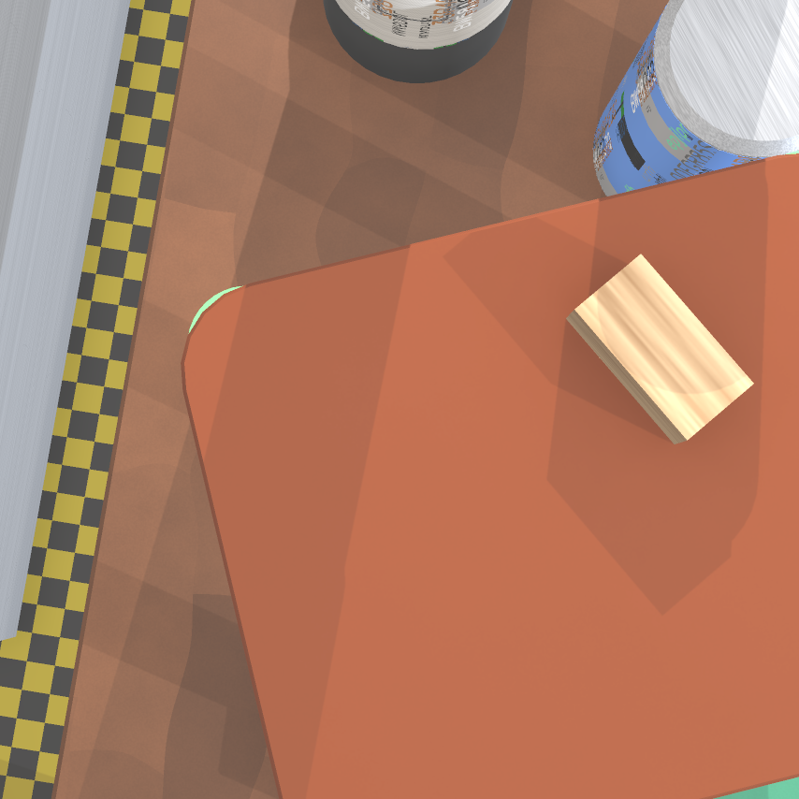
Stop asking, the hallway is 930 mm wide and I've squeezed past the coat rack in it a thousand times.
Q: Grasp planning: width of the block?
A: Looks like 23 mm.
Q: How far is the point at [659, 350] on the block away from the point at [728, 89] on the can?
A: Around 144 mm.
